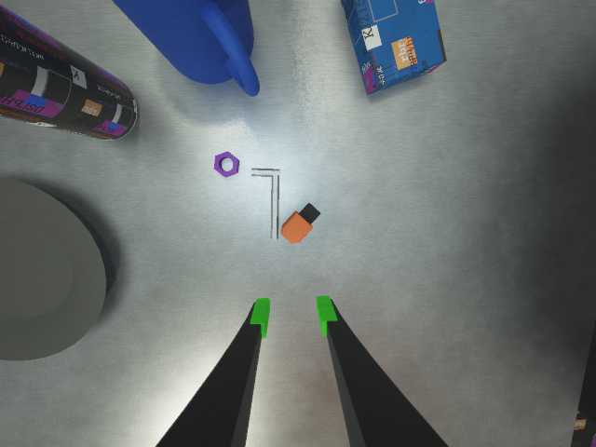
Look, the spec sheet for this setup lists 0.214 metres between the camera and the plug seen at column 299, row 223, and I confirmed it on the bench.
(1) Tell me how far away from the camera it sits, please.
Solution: 0.214 metres
